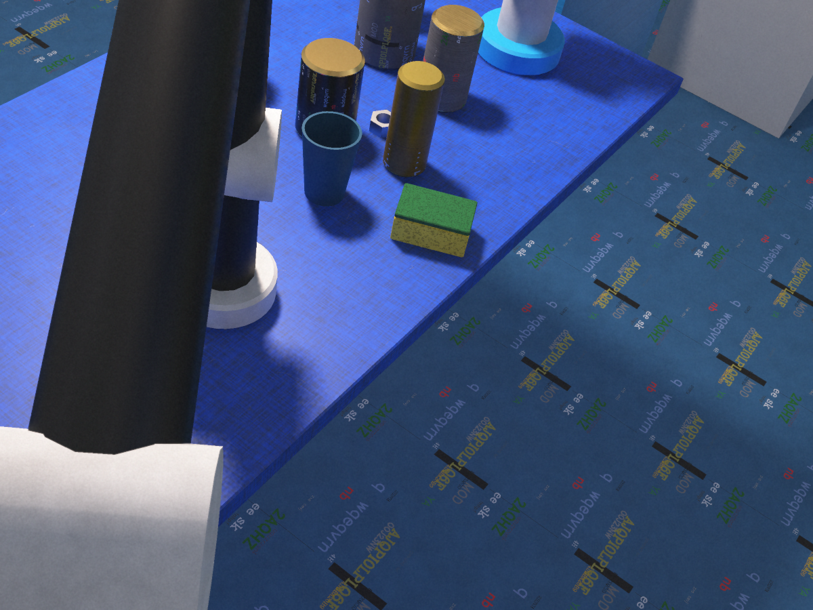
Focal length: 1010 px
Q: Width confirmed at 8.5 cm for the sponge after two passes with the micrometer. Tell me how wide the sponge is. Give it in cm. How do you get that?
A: Actual size: about 8.5 cm (from the question)
Answer: 8.5 cm
